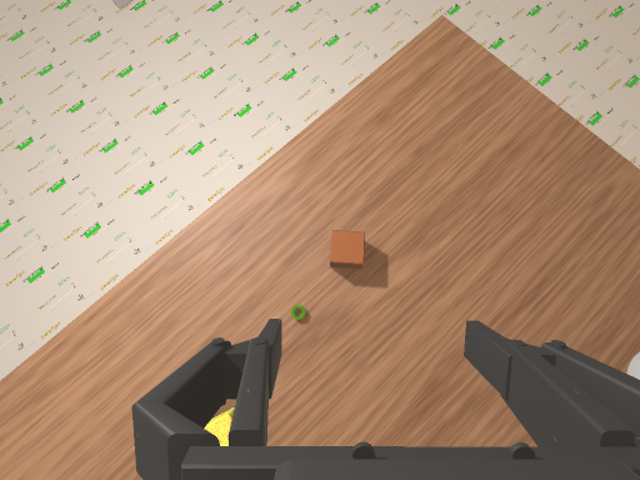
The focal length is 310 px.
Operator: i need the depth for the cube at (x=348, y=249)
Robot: 36.1cm
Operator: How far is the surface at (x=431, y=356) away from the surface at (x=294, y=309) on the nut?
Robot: 17.2cm
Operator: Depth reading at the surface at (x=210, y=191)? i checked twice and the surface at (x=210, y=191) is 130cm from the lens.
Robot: 130cm
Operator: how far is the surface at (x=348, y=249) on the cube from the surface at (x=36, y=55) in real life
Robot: 196.8cm
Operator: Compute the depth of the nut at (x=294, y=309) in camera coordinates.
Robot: 38.2cm
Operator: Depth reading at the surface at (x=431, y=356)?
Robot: 37.5cm
